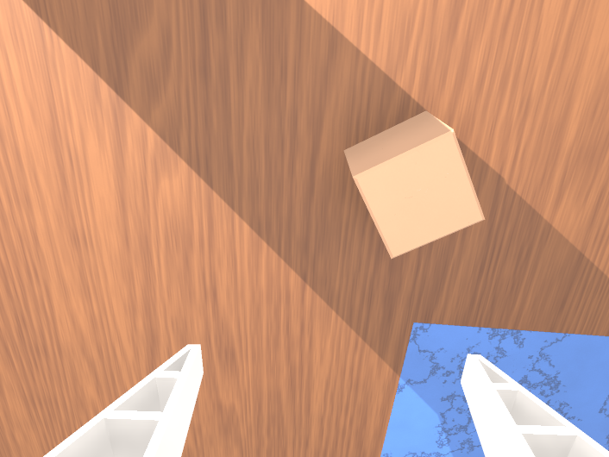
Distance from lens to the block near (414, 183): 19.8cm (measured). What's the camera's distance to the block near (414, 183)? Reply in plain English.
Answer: The answer is 19.8cm.
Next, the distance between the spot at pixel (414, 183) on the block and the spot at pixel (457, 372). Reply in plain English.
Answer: 18cm
